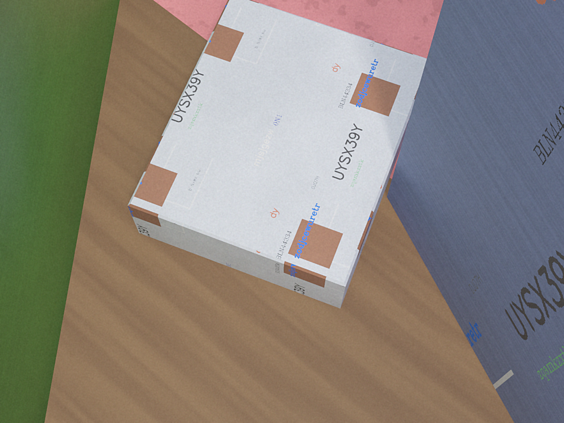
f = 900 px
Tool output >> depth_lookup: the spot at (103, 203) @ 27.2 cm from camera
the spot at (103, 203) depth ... 27.2 cm.
